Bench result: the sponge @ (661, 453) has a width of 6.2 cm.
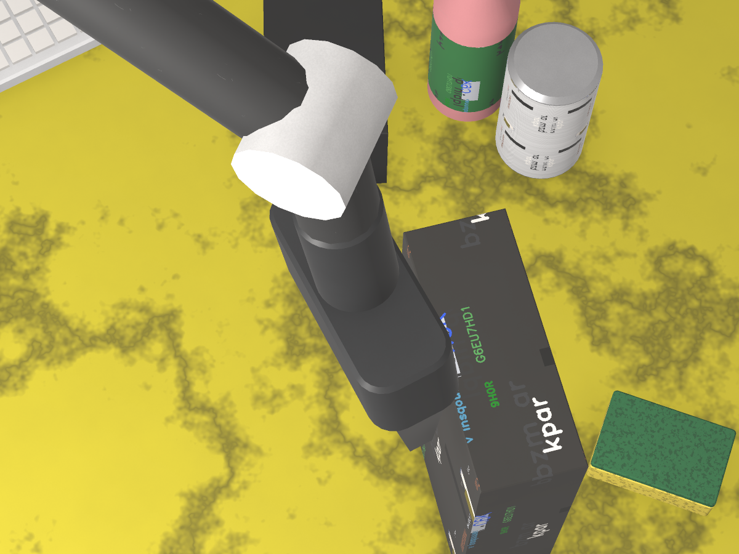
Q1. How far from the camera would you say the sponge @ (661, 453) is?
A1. That's 115.2 cm.

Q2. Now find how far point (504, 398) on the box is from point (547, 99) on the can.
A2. It comes to 27.5 cm.

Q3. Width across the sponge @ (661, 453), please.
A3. 6.2 cm

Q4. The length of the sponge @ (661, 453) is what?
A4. It's 8.8 cm long.

